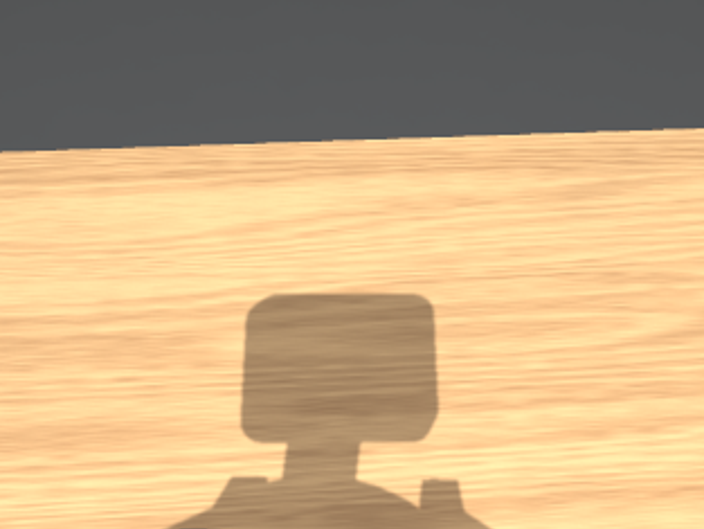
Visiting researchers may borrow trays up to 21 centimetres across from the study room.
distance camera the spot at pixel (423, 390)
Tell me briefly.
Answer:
It's roughly 26.1 centimetres from the lens.
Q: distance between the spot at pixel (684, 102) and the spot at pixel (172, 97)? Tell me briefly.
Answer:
Around 62.4 centimetres.
